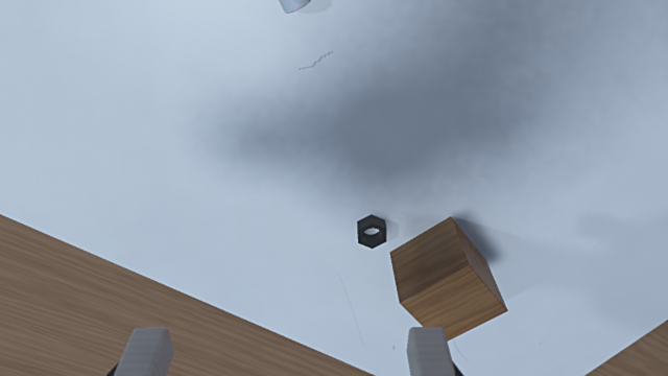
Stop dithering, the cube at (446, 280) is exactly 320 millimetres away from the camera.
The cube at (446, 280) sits 320 millimetres from the camera.
